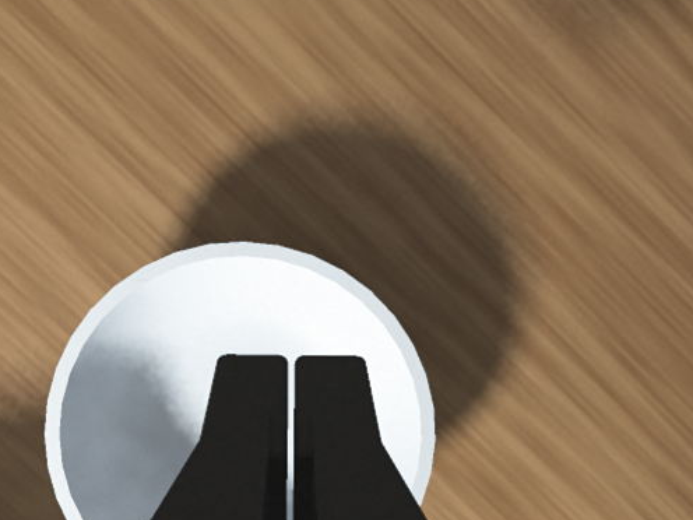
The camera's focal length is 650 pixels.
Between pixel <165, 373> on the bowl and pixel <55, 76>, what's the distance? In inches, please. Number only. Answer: 3
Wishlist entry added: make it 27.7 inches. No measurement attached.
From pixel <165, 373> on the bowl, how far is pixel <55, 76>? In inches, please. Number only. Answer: 3
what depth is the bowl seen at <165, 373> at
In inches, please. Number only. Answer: 6
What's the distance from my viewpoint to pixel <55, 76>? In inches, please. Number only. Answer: 5.9
